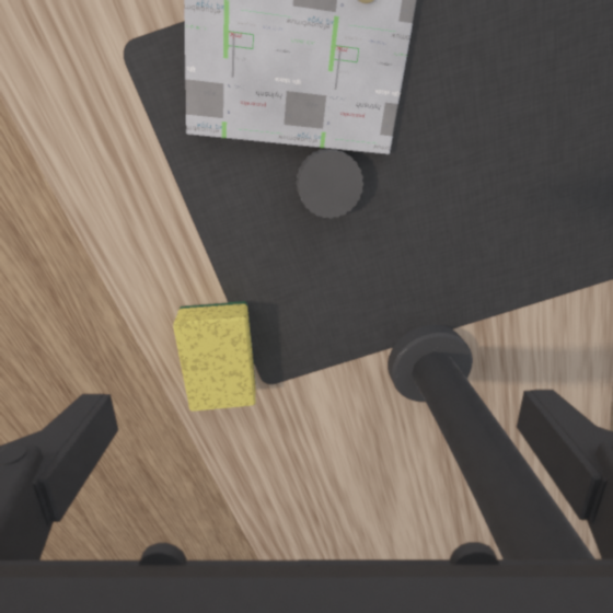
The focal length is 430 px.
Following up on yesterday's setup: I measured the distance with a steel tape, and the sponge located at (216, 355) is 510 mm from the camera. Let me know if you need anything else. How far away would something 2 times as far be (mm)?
1020 mm.
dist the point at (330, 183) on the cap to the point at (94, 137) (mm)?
About 244 mm.
